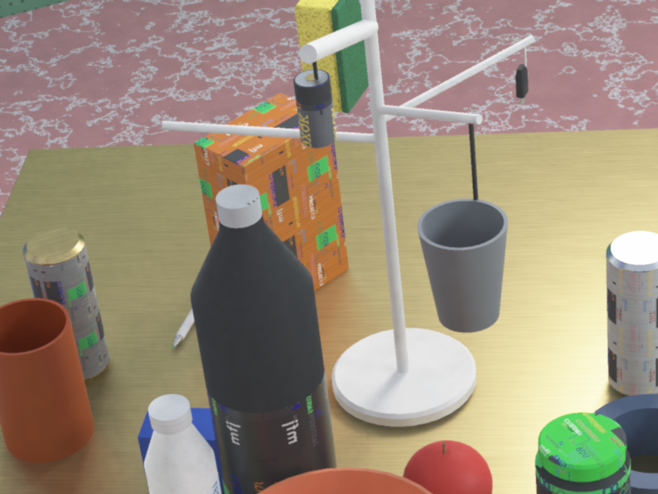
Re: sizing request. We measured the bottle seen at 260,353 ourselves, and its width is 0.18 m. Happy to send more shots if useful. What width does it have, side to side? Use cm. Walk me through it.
Actual size = 18.0 cm (from the question)
So the width is 18.0 cm.
